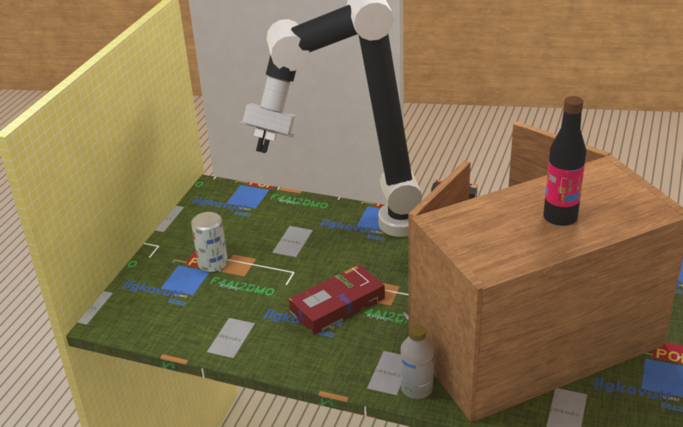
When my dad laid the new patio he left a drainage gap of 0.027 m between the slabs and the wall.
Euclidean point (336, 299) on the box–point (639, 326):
0.6 m
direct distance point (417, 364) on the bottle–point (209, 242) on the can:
0.6 m
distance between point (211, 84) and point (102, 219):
1.4 m
